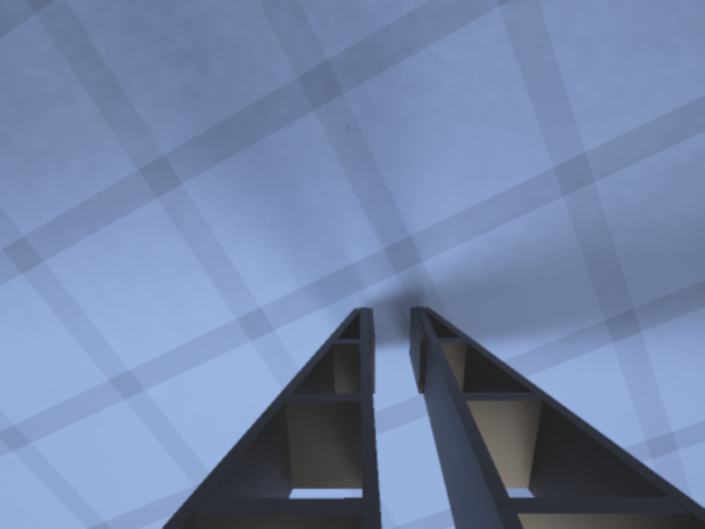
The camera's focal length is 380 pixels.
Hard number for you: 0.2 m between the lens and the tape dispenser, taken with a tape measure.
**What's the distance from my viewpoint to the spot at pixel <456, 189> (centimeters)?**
about 11.1 cm

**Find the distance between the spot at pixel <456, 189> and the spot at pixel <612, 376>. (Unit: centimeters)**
about 8.6 cm

